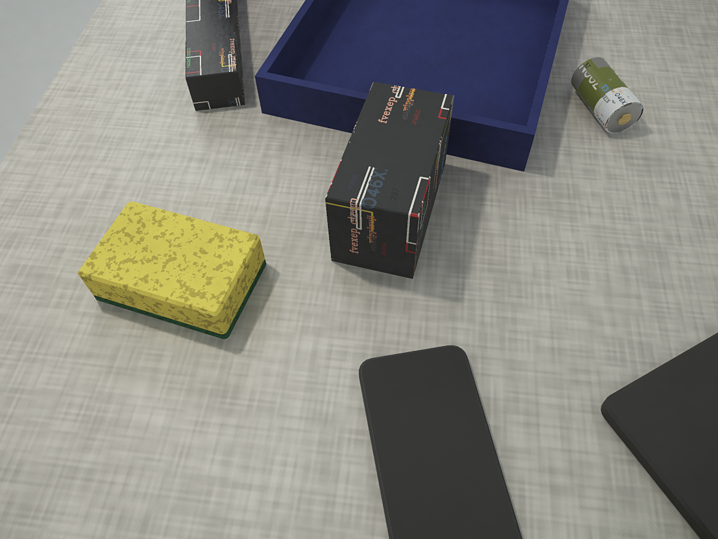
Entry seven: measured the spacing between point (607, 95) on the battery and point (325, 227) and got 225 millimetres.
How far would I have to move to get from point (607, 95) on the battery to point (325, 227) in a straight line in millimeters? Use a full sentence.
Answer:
In the real scene, point (607, 95) on the battery and point (325, 227) are separated by 225 millimetres, point to point.
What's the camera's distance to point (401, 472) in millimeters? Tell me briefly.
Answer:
Point (401, 472) sits 307 millimetres from the camera.
